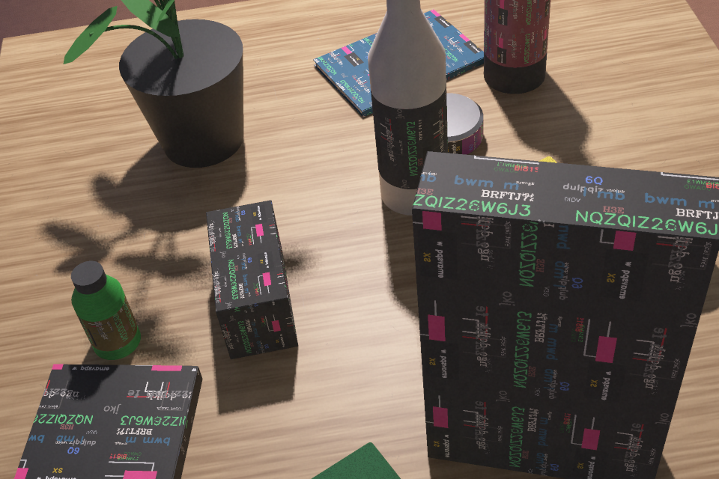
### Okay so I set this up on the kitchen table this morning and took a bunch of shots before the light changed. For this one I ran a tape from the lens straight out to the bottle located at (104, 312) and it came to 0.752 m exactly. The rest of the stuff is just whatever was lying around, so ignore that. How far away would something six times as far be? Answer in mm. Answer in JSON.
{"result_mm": 4512}

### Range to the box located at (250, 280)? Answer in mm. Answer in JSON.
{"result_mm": 757}

